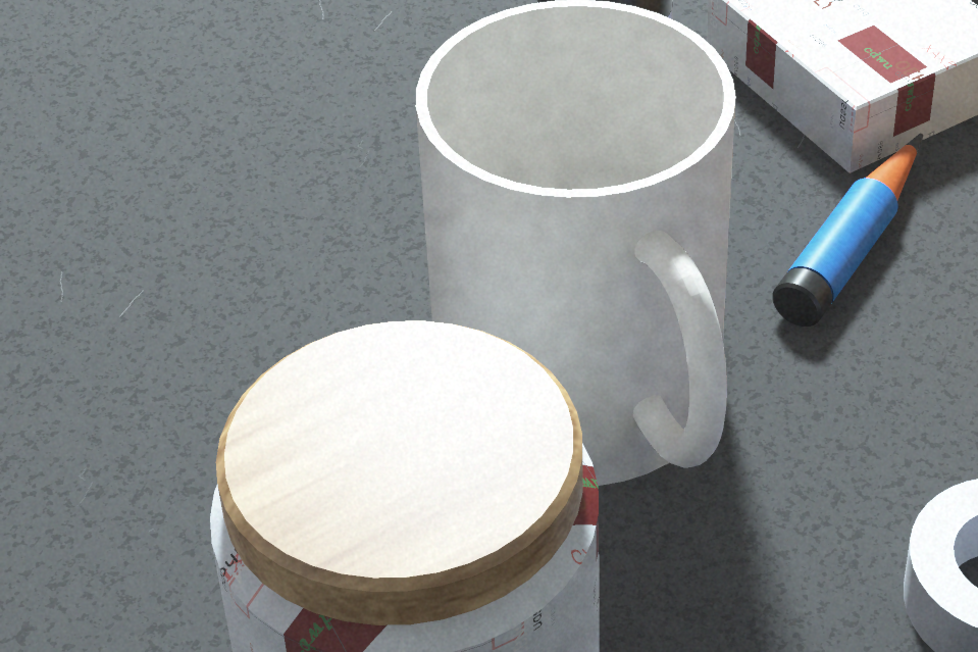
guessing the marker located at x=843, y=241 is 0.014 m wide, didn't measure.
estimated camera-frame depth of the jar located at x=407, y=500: 0.451 m.
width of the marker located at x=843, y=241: 0.017 m.
